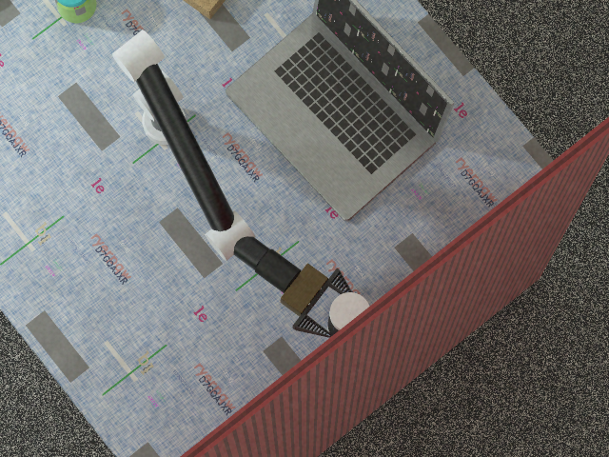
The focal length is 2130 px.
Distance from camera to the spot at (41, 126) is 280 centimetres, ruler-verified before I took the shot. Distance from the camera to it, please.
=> 280 centimetres
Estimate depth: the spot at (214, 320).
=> 274 centimetres
